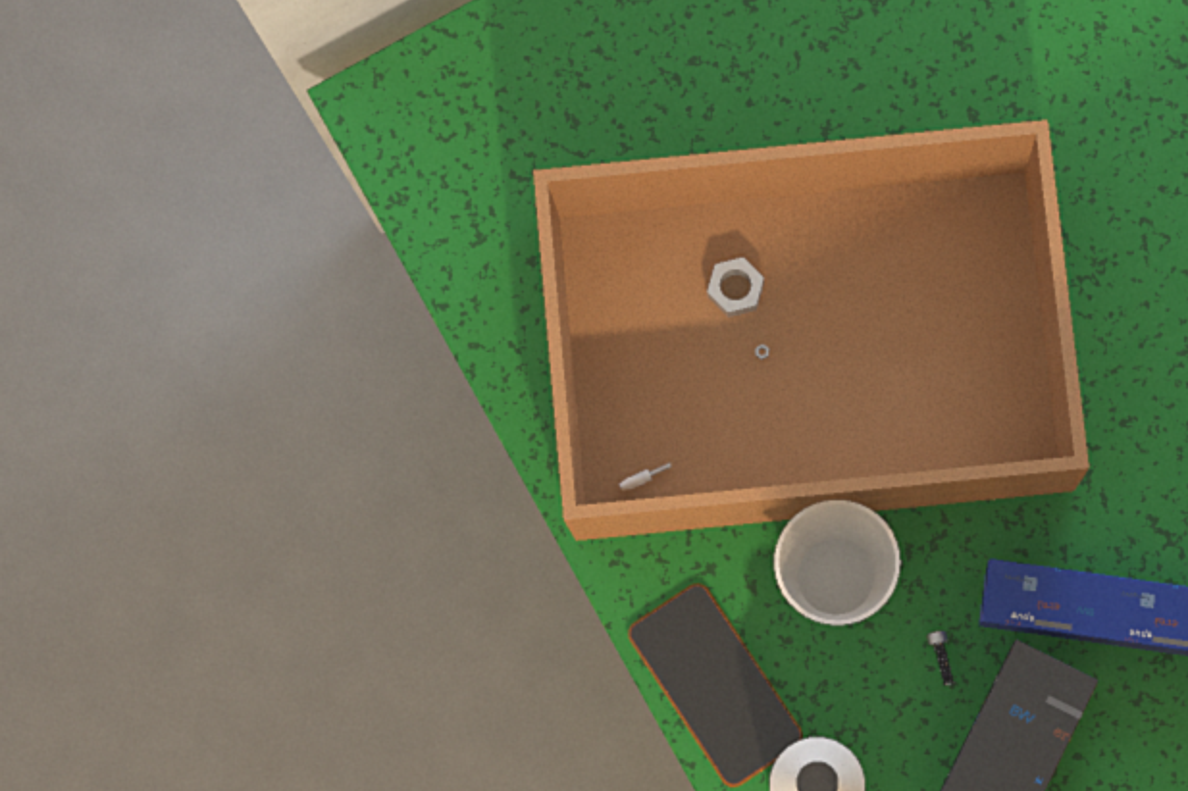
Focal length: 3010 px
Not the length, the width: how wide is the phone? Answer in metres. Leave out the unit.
0.07

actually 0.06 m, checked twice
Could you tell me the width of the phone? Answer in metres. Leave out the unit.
0.06

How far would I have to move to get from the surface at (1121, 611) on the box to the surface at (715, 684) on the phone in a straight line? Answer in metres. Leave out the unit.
0.27

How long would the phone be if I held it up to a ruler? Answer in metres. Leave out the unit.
0.13

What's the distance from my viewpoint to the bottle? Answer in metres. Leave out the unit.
1.82

